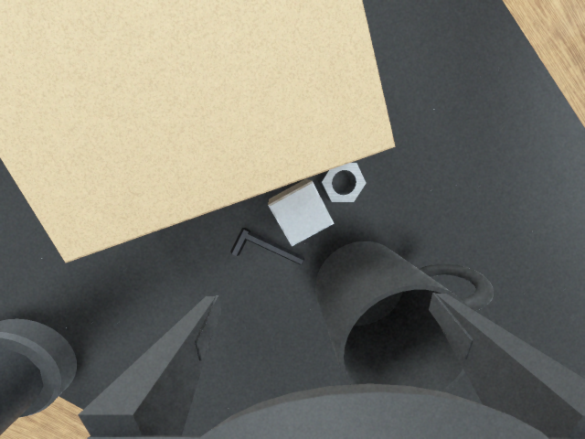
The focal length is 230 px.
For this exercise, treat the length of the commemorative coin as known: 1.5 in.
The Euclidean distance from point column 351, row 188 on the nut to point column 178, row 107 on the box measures 5.5 in.
